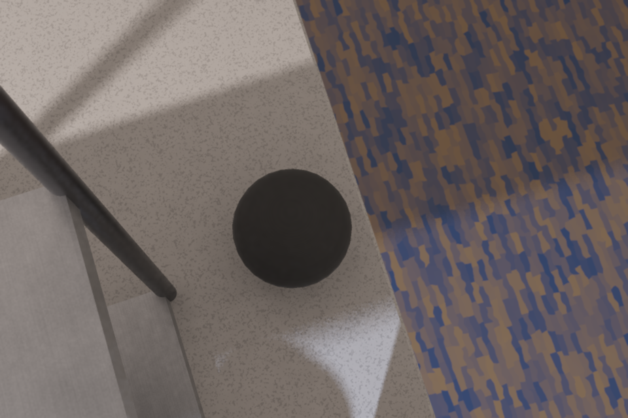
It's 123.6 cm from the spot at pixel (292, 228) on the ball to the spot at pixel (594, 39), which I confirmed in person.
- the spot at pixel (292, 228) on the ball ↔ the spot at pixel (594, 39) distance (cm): 123.6
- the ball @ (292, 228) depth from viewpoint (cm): 42.3
